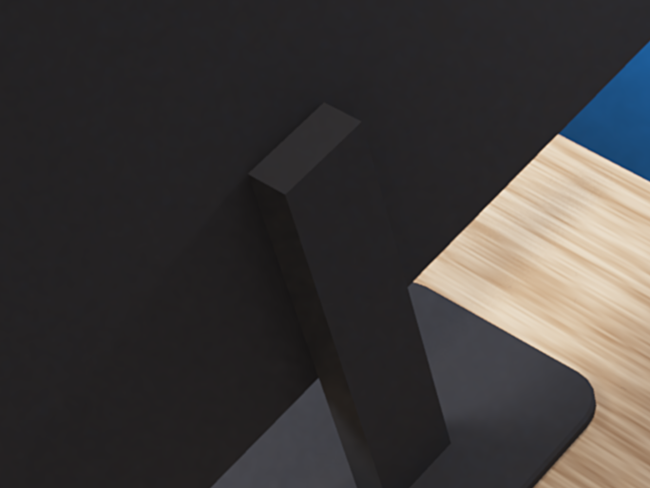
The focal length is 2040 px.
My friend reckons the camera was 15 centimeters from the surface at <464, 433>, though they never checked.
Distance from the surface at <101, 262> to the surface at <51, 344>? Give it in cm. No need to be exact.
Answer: 4
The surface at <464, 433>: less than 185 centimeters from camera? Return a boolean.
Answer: True
